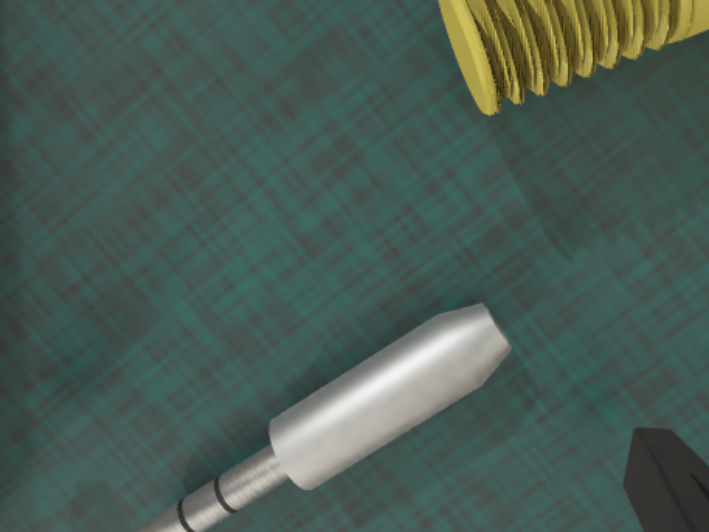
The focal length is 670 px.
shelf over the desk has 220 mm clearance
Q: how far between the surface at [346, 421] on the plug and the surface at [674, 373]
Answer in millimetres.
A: 55 mm
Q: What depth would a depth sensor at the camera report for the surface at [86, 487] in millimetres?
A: 122 mm
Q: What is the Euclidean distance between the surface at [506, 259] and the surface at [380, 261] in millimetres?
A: 20 mm
